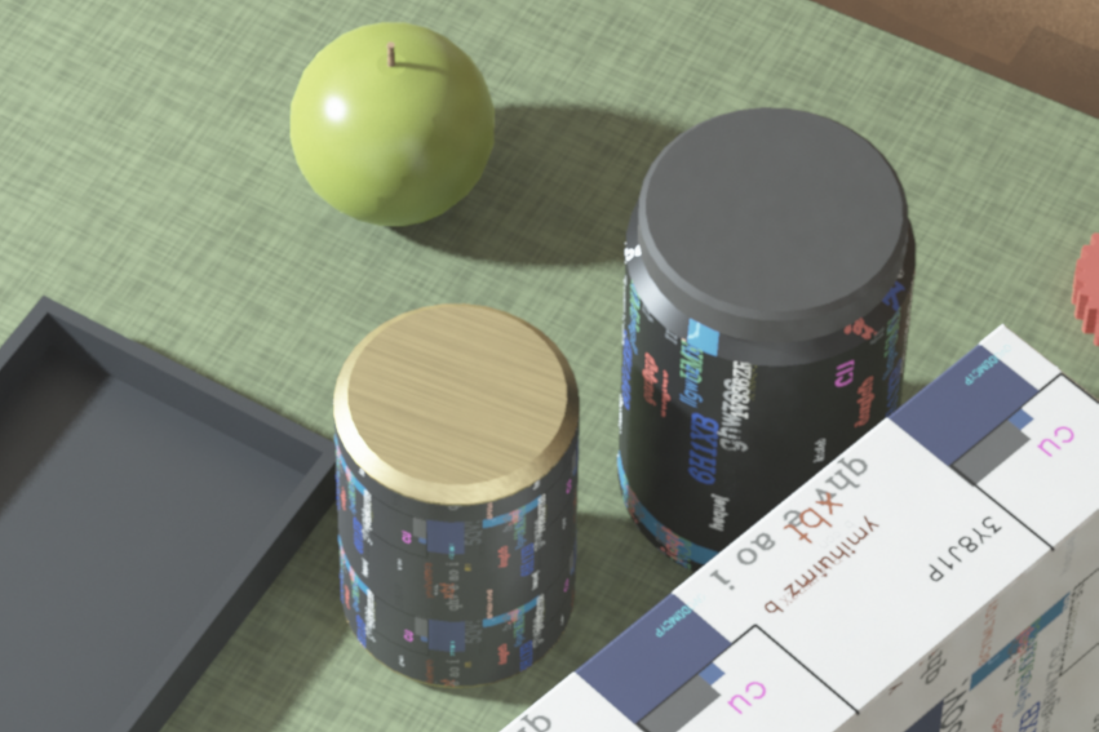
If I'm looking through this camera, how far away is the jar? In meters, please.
1.54 m
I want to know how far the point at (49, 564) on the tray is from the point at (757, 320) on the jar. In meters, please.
0.26 m
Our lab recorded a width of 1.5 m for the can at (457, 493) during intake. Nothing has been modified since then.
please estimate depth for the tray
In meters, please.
1.66 m
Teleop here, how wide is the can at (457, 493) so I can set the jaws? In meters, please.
I think there's been a mix-up: it looks like 0.07 m, not 1.5 m.
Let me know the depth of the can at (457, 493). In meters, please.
1.54 m
